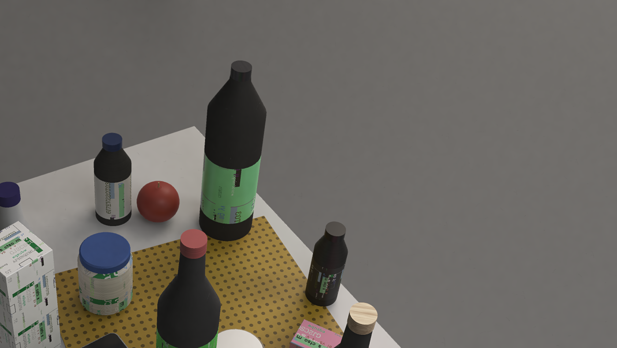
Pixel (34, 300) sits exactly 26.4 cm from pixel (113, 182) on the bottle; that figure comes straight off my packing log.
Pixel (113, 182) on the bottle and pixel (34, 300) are 26.4 cm apart.
